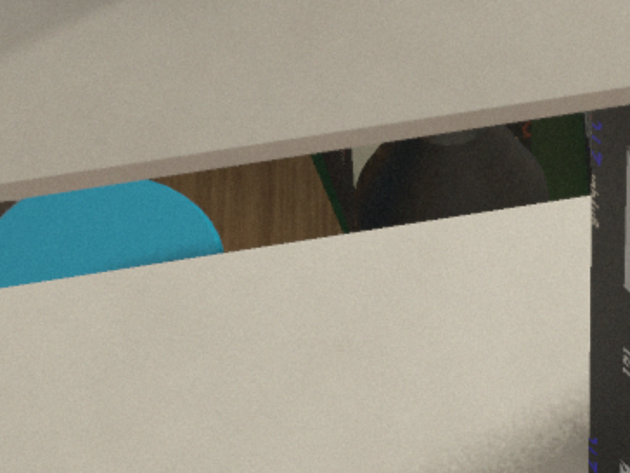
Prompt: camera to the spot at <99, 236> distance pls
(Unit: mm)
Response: 1169 mm

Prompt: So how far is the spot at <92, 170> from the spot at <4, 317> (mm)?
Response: 295 mm

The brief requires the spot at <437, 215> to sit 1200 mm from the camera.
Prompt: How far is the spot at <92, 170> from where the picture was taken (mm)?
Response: 683 mm

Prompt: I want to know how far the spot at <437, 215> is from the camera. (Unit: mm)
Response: 1124 mm

